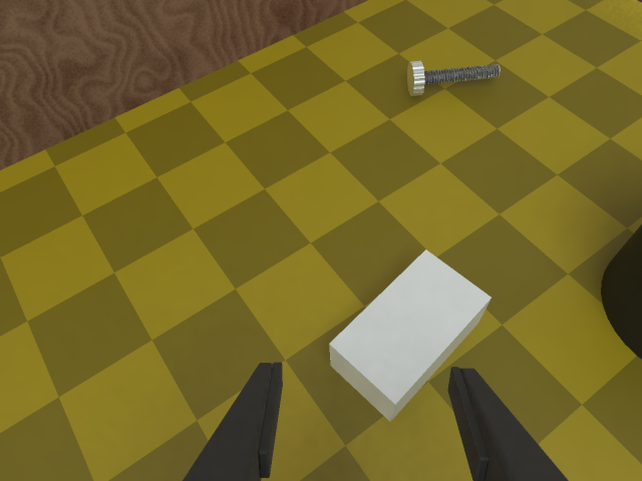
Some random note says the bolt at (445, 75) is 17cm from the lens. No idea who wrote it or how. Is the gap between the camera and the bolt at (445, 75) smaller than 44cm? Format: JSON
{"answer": true}

